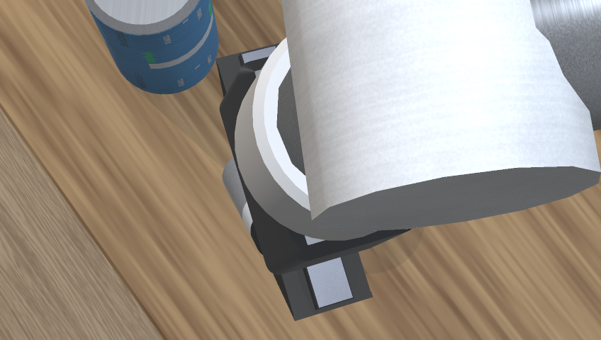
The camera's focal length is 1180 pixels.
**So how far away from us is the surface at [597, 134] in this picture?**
Close to 28.4 inches.

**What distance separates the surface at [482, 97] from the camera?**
It's roughly 10.2 inches from the lens.

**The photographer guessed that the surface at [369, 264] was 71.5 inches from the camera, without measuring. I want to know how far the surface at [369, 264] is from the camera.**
Estimated at 27.7 inches.

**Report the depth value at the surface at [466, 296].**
Its depth is about 27.6 inches.

